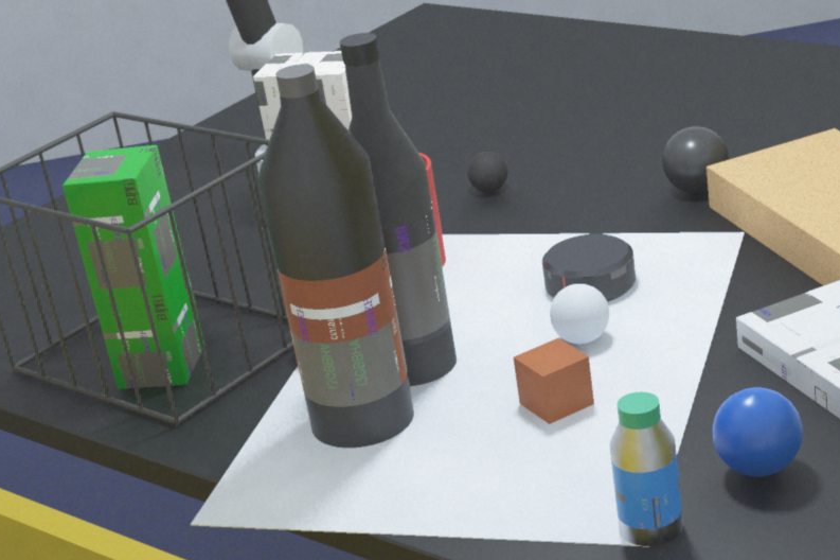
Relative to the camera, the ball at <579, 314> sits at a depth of 1.51 m.
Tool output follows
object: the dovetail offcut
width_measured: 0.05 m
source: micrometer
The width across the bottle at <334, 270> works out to 0.09 m.
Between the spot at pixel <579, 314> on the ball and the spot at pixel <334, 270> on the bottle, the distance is 0.25 m.
